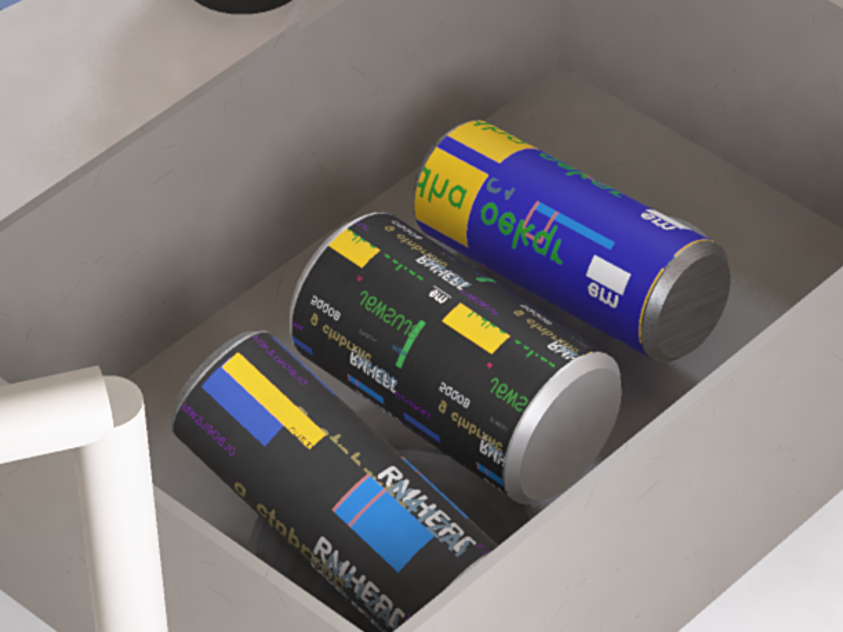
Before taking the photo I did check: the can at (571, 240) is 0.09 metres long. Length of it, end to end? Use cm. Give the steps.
True size ≈ 9.0 cm (given)
No estimate is needed, so the answer is 9.0 cm.
